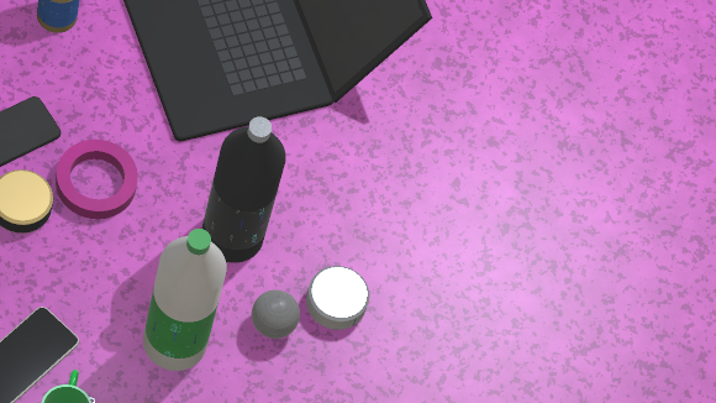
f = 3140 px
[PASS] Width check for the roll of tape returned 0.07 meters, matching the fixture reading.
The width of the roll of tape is 0.07 meters.
